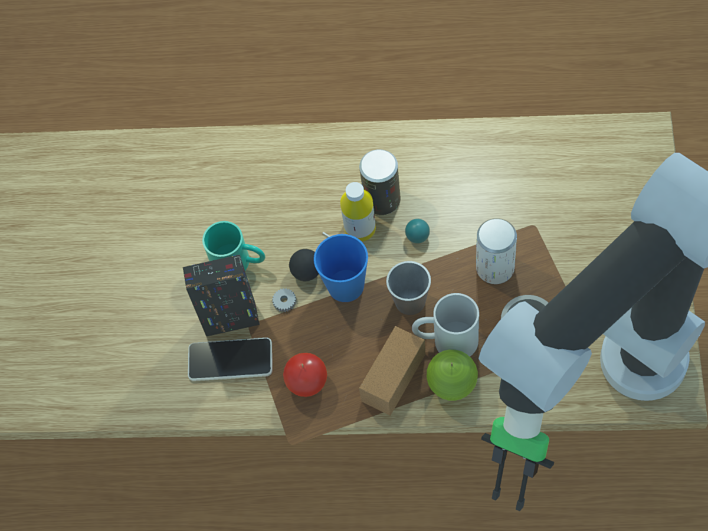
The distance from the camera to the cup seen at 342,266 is 7.5 feet.
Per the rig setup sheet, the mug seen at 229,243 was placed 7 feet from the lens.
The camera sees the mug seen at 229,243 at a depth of 7 feet.
